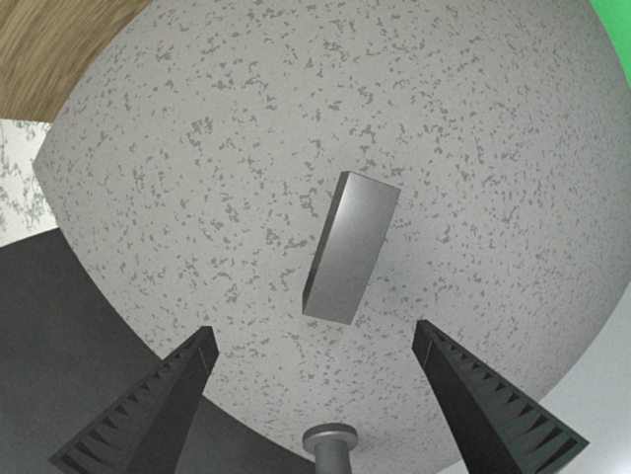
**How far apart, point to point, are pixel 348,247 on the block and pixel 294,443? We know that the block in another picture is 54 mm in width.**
around 367 mm

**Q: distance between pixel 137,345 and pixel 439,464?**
around 788 mm

